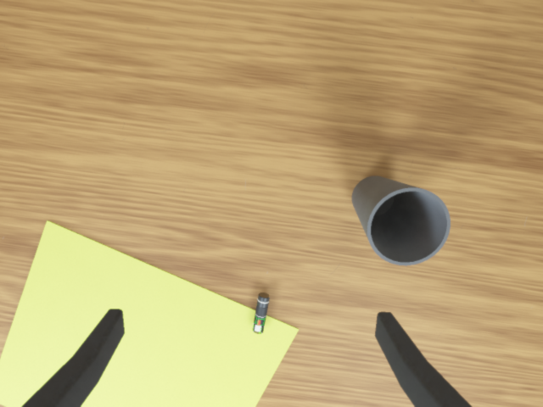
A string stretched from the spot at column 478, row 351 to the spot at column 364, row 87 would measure 362 mm.
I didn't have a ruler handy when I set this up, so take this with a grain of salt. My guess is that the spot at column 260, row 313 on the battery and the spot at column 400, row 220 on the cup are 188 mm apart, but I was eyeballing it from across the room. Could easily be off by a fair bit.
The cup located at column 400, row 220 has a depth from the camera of 423 mm.
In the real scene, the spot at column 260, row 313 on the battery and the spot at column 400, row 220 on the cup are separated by 196 mm, point to point.
